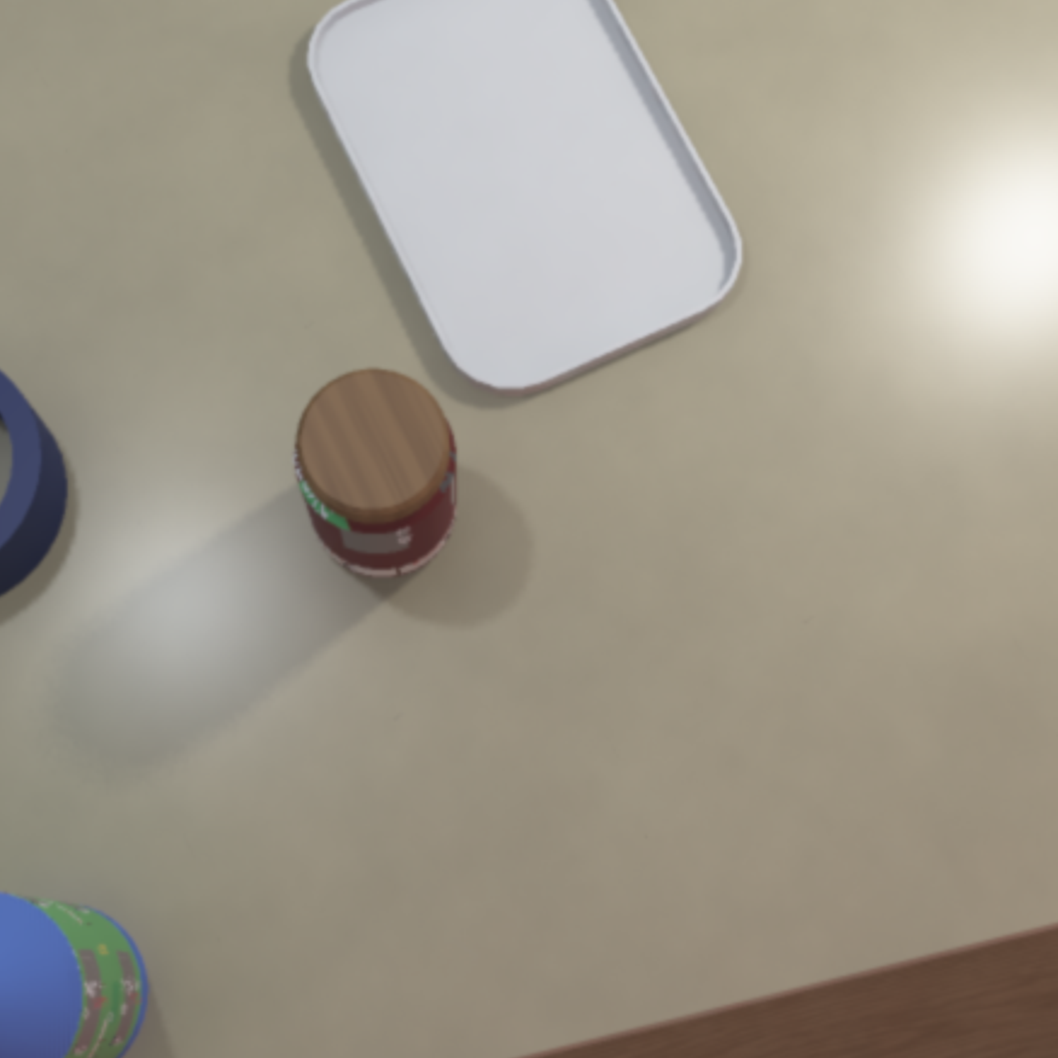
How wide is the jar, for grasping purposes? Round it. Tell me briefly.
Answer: For the jar, the width is 0.06 m.
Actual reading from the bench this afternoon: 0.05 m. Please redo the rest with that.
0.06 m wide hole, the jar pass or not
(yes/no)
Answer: Yes
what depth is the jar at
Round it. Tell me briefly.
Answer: The z-distance from the camera to the jar is 0.55 m.
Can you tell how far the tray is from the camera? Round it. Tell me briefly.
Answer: In camera coordinates, the tray has a depth of 0.67 m.
